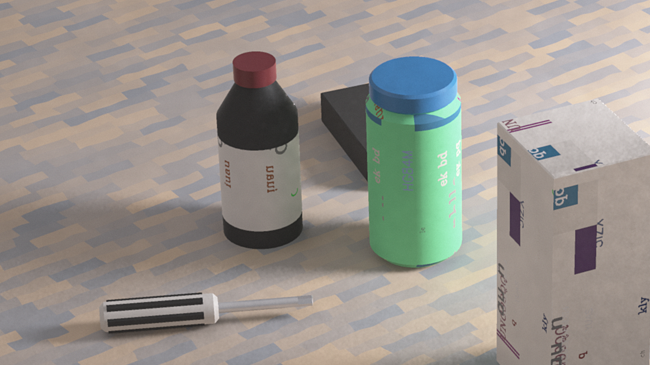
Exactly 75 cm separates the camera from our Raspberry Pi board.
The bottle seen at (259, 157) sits 172 cm from the camera.
